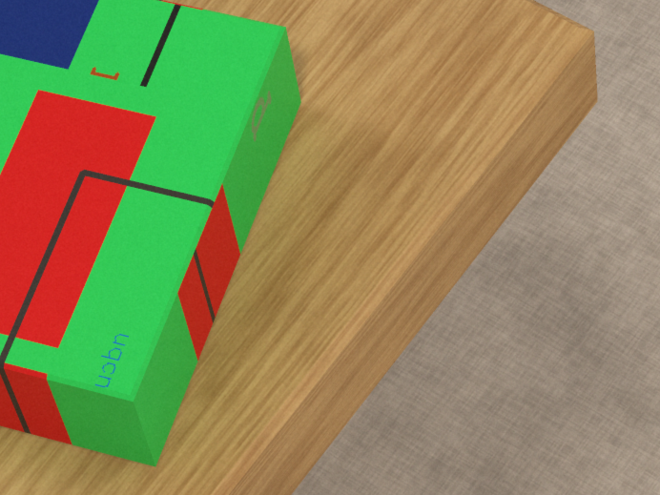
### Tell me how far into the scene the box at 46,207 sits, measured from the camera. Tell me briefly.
It's roughly 56.6 cm from the lens.

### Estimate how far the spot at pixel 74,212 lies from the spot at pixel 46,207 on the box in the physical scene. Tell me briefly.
Looks like 0.6 cm.

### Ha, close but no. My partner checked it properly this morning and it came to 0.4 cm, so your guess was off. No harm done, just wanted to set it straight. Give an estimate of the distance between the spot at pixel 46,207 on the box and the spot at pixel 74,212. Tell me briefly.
I'll go with the given 0.4 cm.

